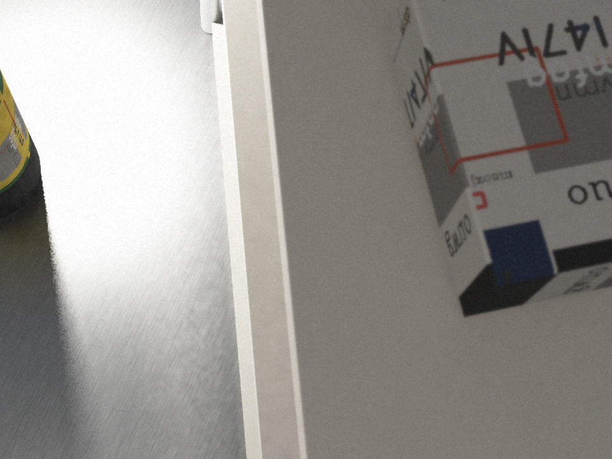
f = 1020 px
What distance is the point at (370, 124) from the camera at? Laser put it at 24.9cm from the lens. 24.9cm.
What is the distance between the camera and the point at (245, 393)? 68.4cm.
